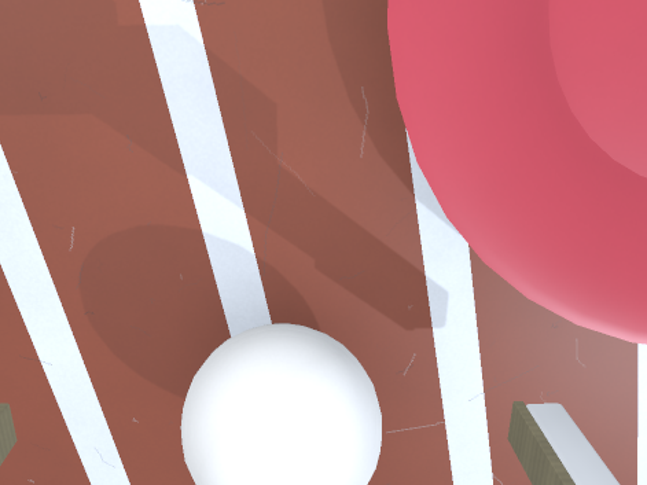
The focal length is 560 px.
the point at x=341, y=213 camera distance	12.7 centimetres.
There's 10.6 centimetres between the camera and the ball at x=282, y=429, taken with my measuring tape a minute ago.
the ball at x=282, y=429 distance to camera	10.6 centimetres.
